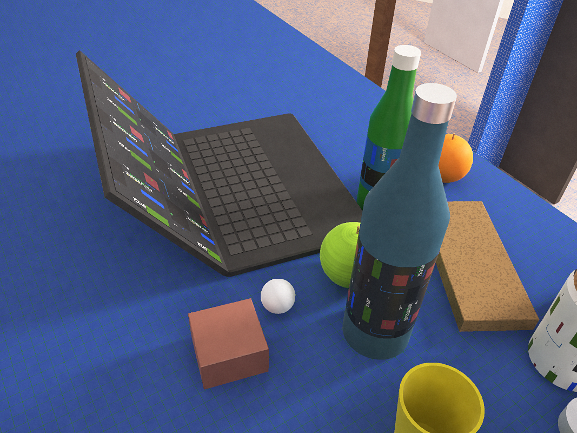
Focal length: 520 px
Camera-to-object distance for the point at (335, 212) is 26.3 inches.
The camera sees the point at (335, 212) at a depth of 26.3 inches.
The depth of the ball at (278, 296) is 21.2 inches.
